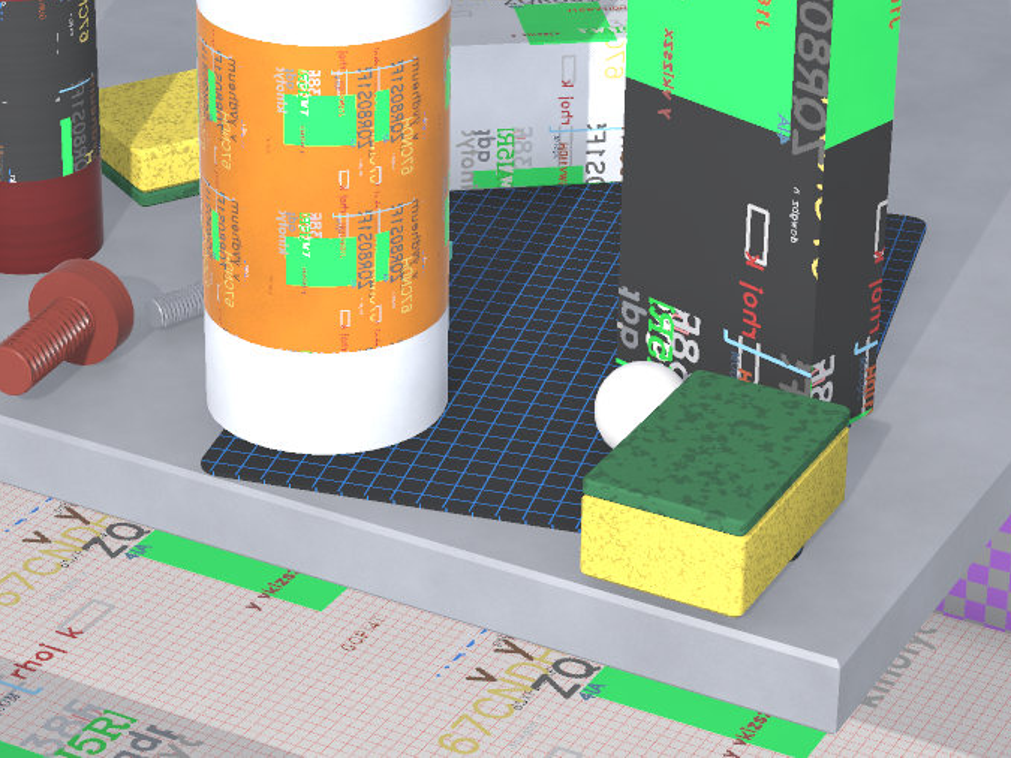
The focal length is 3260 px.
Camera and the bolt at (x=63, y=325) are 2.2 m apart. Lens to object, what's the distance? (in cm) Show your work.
Depth = 220.0 cm (given)
Answer: 220.0 cm
